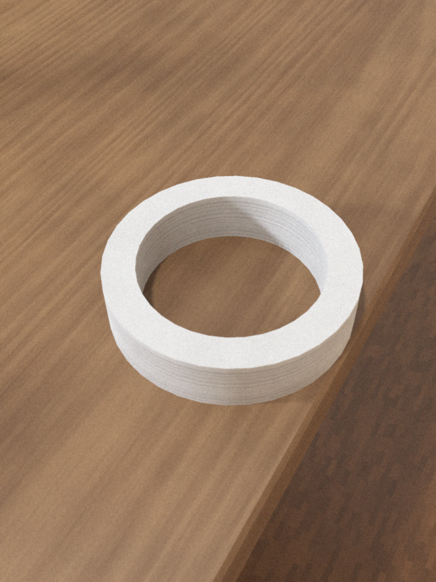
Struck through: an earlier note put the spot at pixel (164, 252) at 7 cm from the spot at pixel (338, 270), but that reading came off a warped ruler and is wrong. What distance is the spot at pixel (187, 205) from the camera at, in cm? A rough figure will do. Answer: The depth of the spot at pixel (187, 205) is 30 cm.
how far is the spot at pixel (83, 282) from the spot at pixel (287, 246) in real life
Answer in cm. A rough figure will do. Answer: Going straight from the spot at pixel (287, 246) to the spot at pixel (83, 282) covers 9 cm.
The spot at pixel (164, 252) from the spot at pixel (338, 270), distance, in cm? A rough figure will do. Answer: From the spot at pixel (164, 252) to the spot at pixel (338, 270) it is 8 cm.
